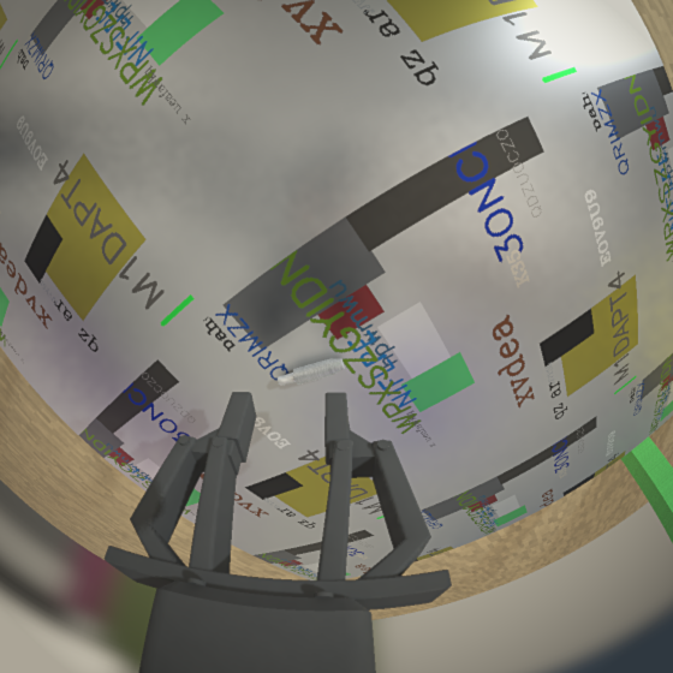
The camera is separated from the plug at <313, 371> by 169 mm.
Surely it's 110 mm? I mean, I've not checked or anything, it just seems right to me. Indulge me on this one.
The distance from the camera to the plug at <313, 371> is 169 mm.
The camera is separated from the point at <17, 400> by 1138 mm.
